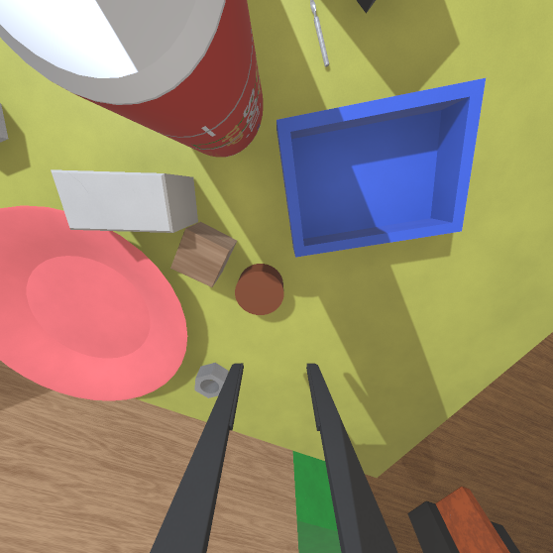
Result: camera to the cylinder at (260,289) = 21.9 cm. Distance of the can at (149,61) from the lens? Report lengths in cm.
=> 6.2 cm
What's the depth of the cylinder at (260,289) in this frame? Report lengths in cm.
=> 21.9 cm
